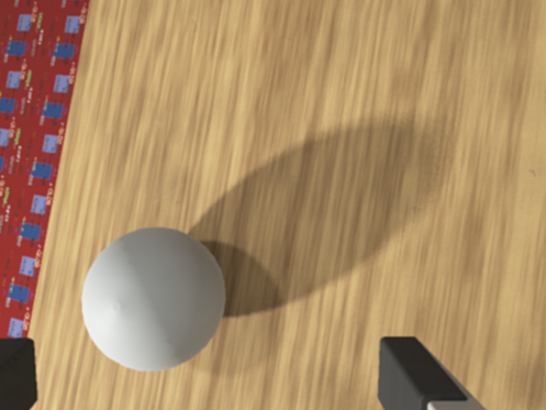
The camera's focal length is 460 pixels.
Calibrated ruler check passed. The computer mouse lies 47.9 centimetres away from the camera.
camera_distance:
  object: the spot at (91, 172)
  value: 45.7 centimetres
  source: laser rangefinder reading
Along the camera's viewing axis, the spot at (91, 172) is 45.7 centimetres out.
